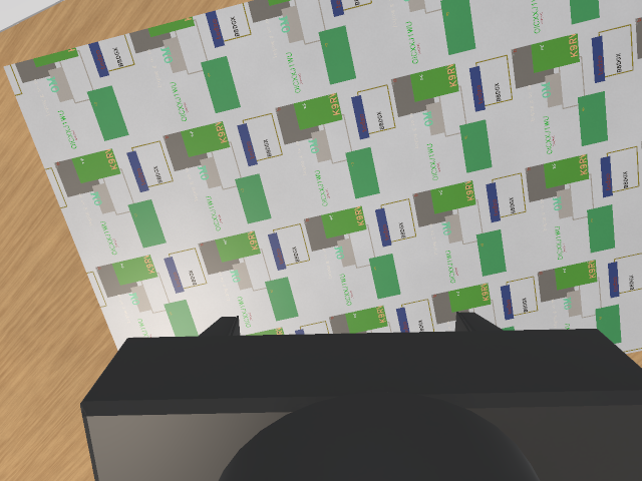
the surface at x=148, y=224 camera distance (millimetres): 242
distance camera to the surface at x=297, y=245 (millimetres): 245
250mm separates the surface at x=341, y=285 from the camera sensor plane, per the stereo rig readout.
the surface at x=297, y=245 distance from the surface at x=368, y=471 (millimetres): 180
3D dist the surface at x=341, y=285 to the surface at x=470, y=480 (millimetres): 184
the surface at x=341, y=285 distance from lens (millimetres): 250
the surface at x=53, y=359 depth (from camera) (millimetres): 263
